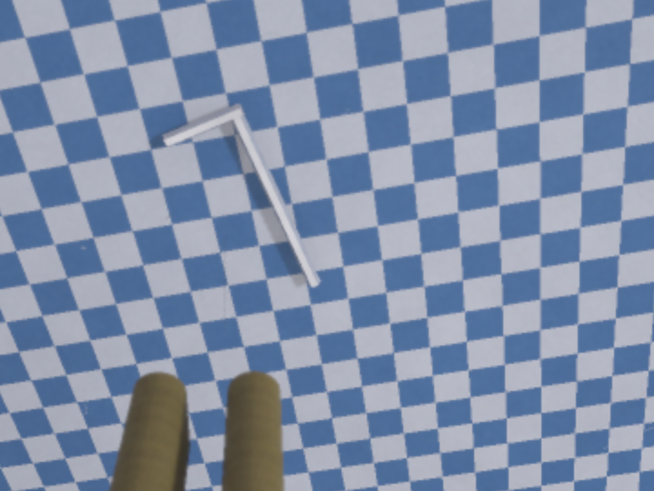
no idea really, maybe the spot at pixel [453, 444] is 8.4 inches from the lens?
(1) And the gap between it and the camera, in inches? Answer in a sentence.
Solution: The spot at pixel [453, 444] has a depth from the camera of 9.5 inches.
